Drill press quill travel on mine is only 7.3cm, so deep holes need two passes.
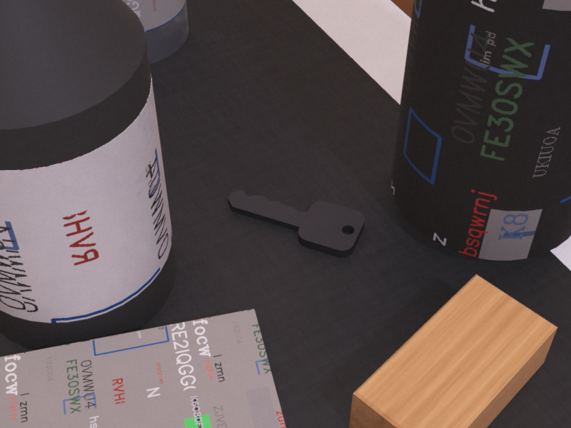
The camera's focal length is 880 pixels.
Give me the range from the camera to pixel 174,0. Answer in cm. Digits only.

33.1

